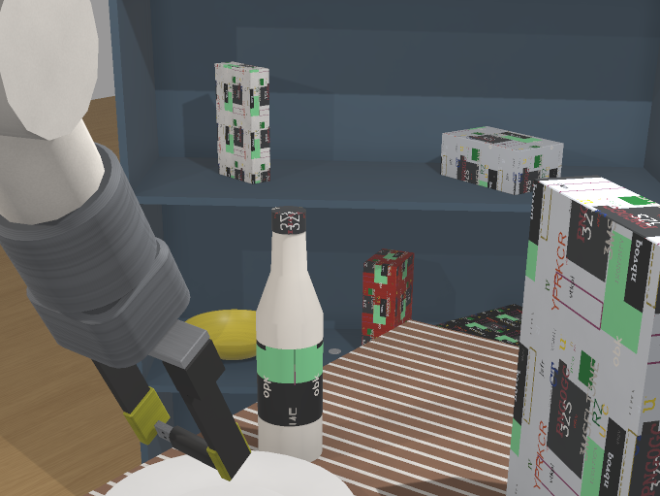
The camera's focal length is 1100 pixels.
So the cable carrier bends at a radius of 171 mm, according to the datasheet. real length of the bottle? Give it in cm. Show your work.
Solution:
Distance from the camera: about 97.7 cm
Opposite edges: (289, 206), (289, 455)
Span in the image = 455 - 206 = 249 px
Actual span = distance from the camera * span in the image / focal length = 97.7 * 249 / 1100 = 22.1 cm
